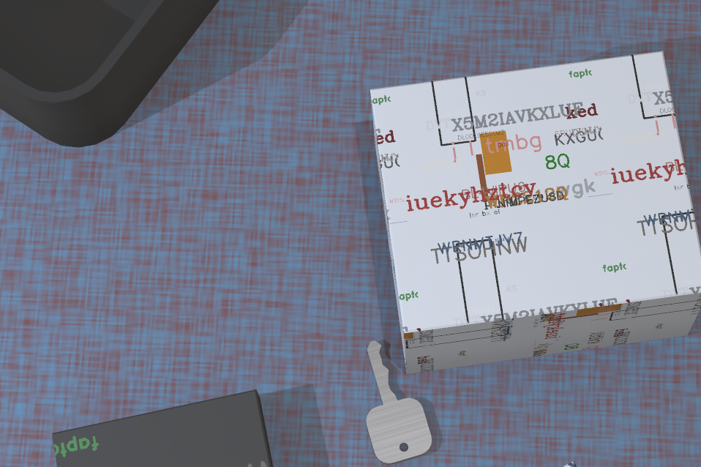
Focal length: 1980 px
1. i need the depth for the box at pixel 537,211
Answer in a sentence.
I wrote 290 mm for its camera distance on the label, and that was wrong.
It's about 836 mm away.
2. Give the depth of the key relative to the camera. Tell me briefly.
Close to 882 mm.
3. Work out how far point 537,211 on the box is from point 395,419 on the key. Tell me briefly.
Estimated: 121 mm.
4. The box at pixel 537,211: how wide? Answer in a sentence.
I'd say 129 mm.
